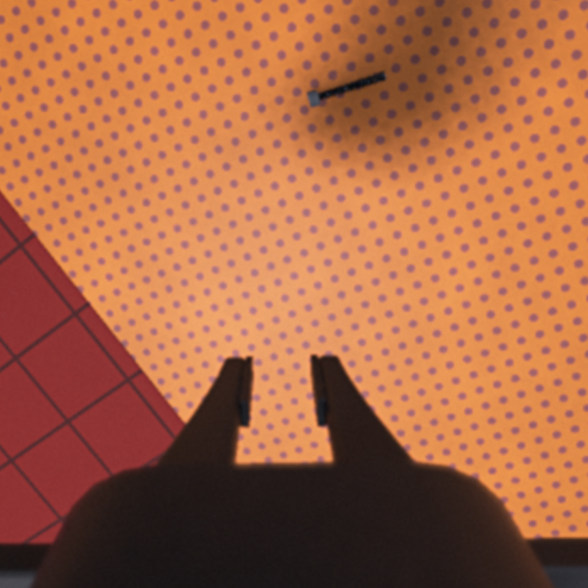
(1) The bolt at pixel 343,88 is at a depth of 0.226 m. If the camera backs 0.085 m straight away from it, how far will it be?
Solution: 0.311 m
